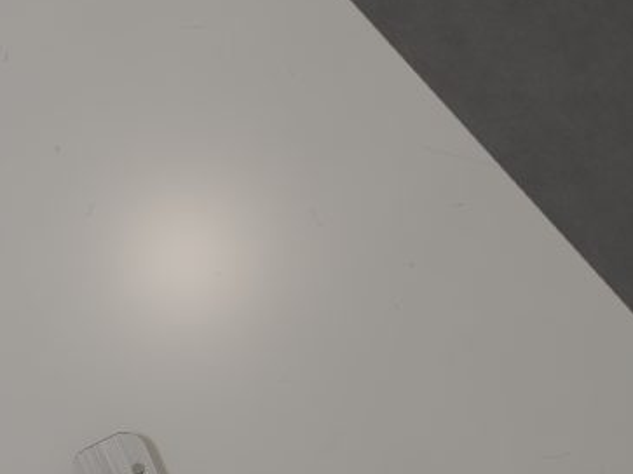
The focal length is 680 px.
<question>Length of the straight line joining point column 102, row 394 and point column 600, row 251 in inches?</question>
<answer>Around 53.9 inches.</answer>
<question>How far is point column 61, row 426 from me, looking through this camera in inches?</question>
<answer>Around 8.3 inches.</answer>
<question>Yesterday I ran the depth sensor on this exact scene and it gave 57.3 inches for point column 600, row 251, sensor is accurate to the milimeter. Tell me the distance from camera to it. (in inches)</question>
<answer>57.3 inches.</answer>
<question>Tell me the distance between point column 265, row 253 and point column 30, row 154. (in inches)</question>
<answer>Around 3.6 inches.</answer>
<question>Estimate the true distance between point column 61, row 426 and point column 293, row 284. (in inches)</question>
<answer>Around 3.6 inches.</answer>
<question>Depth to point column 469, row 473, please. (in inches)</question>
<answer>Around 9.9 inches.</answer>
